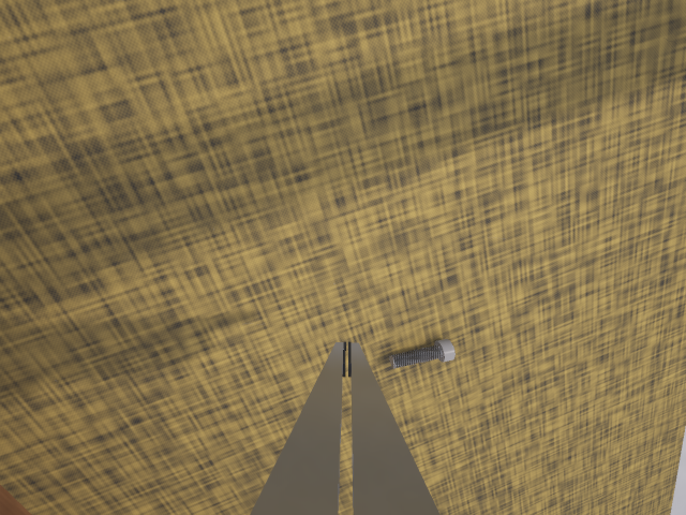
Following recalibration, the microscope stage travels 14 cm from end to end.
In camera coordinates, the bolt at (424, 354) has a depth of 21.5 cm.
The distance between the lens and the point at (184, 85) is 14.8 cm.
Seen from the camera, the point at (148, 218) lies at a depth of 16.3 cm.
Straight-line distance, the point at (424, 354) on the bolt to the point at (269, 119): 18.4 cm.
